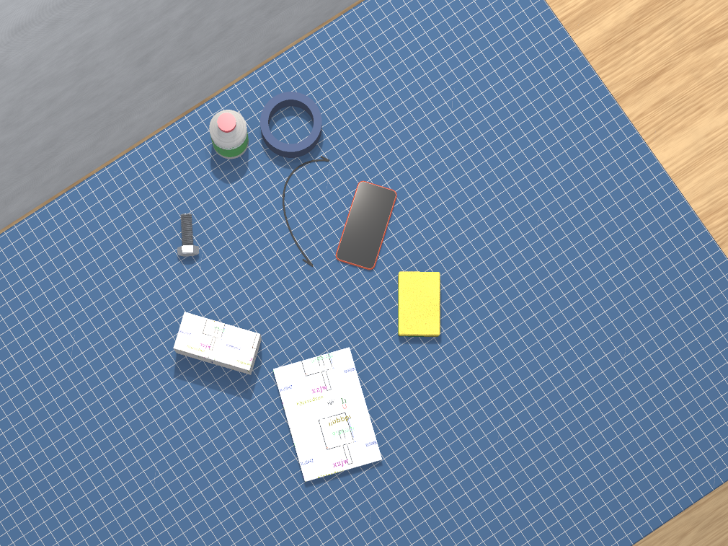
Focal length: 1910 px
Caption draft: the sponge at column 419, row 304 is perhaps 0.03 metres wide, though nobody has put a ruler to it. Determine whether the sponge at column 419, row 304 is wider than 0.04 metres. Yes
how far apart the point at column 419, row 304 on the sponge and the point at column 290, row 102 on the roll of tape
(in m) ~0.4 metres
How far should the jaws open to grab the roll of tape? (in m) Something like 0.1 metres.
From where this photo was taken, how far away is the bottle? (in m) 3.11 metres.
